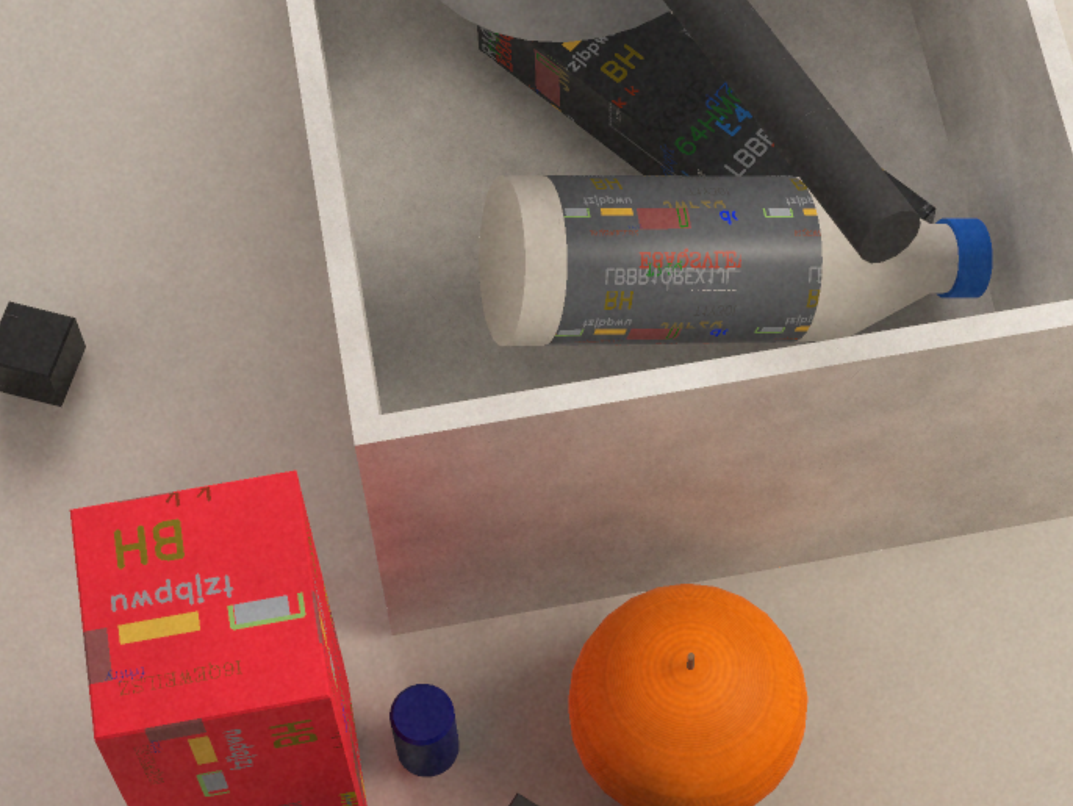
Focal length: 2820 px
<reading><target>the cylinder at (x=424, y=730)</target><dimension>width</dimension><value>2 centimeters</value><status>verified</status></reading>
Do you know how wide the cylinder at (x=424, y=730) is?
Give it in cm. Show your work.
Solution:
Real span ≈ 2.0 cm (given)
So the width is 2.0 cm.
